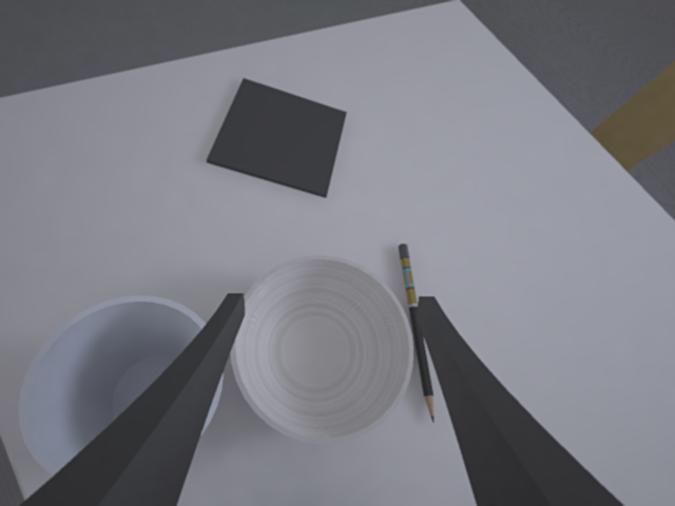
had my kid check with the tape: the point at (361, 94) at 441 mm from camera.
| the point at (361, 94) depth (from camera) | 441 mm |
